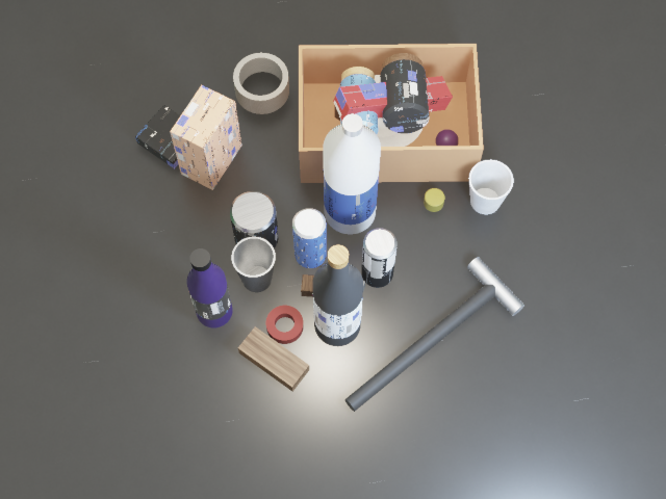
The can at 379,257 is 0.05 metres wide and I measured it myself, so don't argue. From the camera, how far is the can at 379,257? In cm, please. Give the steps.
Physical size ~ 5.0 cm (given)
Opposite edges: (362, 256), (395, 259)
Size in the image = sqrt((395 - 362)**2 + (259 - 256)**2) = 33 px
Focal length ~ 1210 px
Distance from the camera = focal length * physical size / size in the image = 1210 * 5.0 / 33 = 183.3 cm
